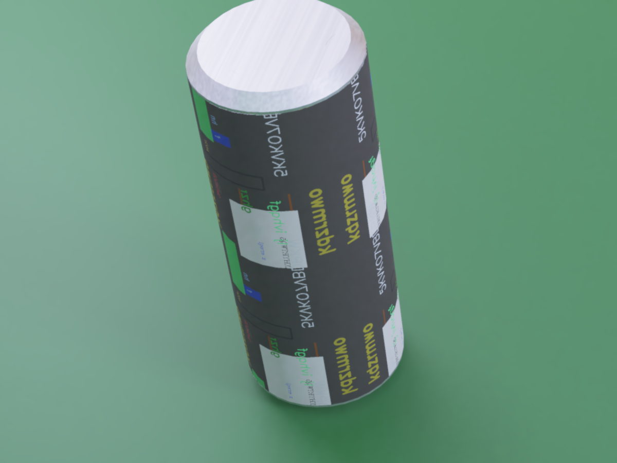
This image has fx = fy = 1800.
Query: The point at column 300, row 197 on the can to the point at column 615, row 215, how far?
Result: ~16.3 centimeters
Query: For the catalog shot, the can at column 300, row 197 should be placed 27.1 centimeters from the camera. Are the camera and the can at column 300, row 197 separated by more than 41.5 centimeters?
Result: yes
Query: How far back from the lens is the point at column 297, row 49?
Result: ~51.7 centimeters
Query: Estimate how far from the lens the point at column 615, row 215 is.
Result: ~64.4 centimeters
